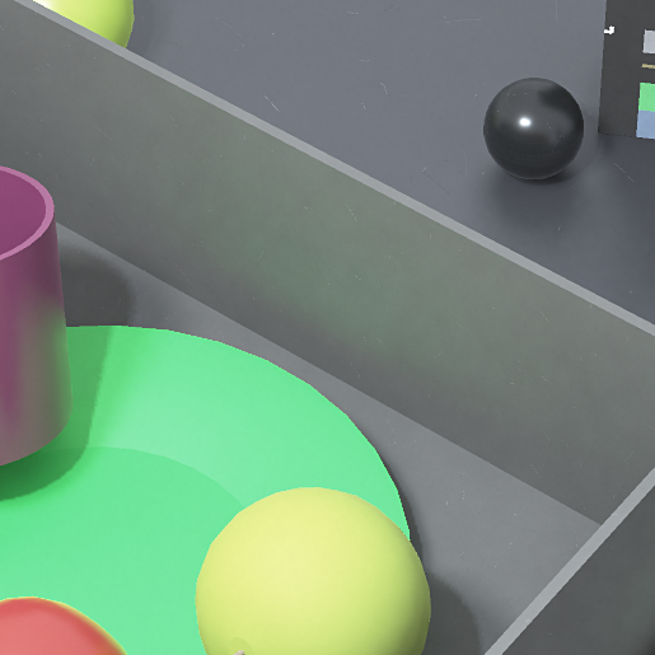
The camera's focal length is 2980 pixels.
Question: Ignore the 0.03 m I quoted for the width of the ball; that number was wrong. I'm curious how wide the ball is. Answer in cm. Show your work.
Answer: Depth ≈ 125.4 cm
Edges: (483, 128), (583, 128)
Apparent size = 583 − 483 = 100 px
Physical size = depth × apparent size ÷ focal length = 125.4 × 100 ÷ 2980 = 4.2 cm
